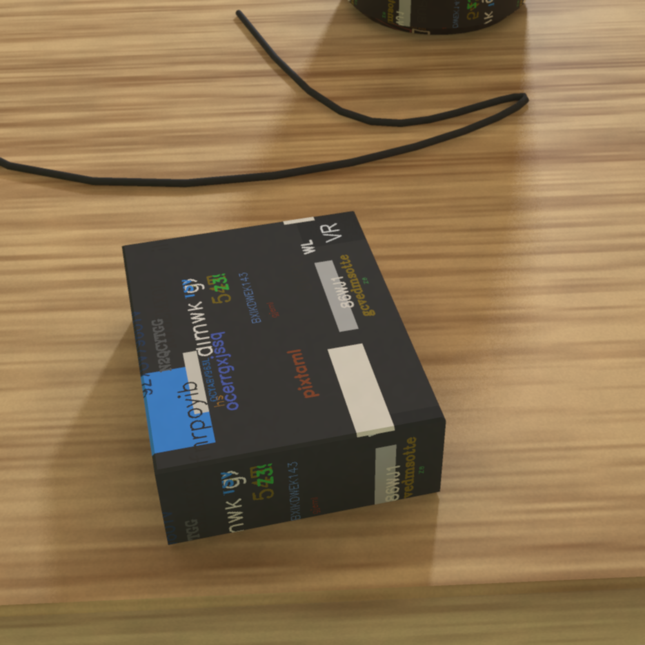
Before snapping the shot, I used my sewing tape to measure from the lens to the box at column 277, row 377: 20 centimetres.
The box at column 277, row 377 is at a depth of 20 centimetres.
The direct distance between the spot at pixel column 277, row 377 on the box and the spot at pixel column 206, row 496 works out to 2.6 centimetres.
